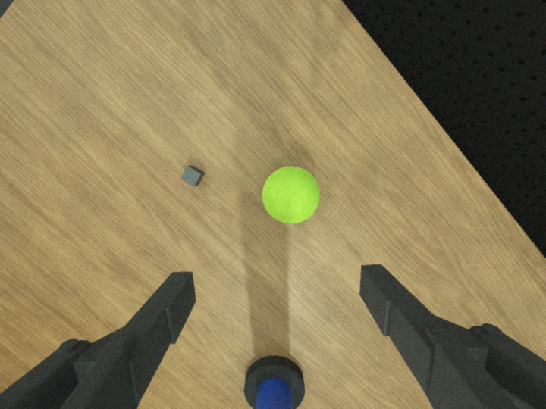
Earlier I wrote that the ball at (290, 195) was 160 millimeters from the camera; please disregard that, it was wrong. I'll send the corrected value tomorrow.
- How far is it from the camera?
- ~242 millimeters
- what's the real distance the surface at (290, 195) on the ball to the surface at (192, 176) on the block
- ~127 millimeters
